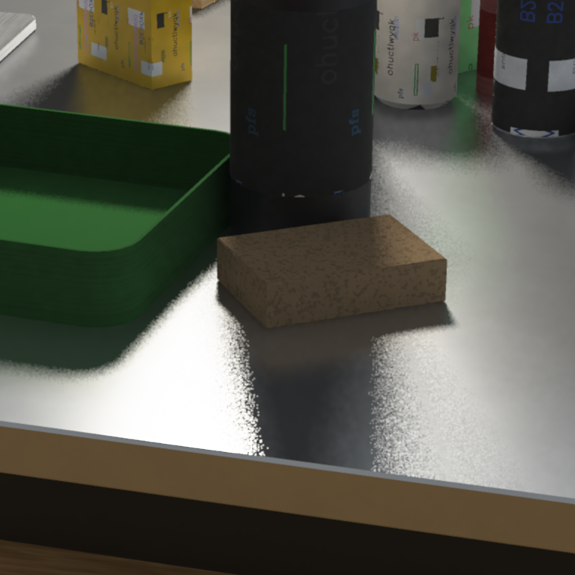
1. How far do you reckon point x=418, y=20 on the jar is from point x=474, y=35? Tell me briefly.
Close to 12.3 cm.
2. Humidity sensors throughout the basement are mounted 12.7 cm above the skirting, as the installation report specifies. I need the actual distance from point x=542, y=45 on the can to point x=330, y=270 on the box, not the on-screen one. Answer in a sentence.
The distance is about 34.4 cm.
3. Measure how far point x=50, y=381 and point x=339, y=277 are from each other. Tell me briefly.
Close to 18.2 cm.
